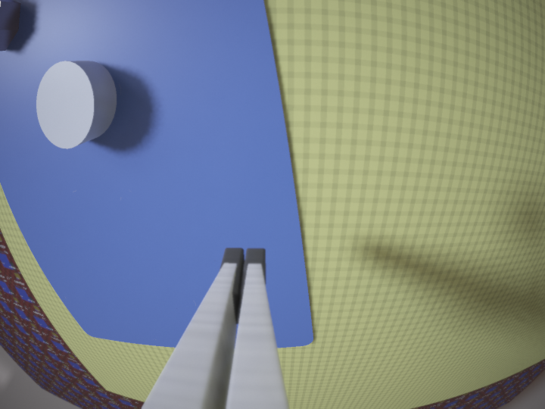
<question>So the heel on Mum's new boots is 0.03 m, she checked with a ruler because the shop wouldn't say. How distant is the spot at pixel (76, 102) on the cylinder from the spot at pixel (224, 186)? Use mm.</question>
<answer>97</answer>
